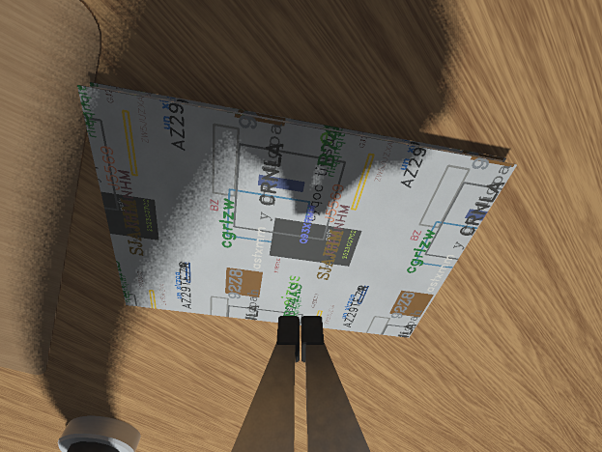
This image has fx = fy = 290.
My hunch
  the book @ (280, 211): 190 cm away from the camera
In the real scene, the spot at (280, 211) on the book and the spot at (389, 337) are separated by 17.2 cm, point to point.
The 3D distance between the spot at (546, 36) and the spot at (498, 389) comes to 34 cm.
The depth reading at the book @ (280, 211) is 17.9 cm.
